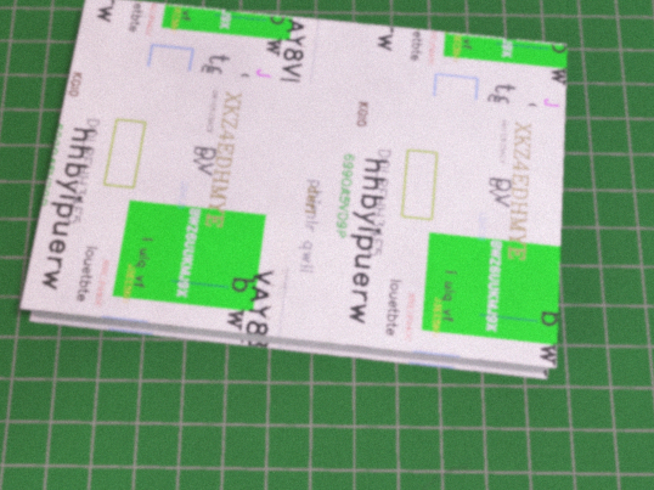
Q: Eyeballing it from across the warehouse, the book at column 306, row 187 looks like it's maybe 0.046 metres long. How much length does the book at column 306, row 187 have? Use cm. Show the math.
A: Depth ~ 44.8 cm
Endpoints: (52, 155), (561, 212)
Size in the image = sqrt((561 - 52)**2 + (212 - 155)**2) = 512 px
Focal length ~ 1200 px
Real size = depth * size in the image / focal length = 44.8 * 512 / 1200 = 19.1 cm
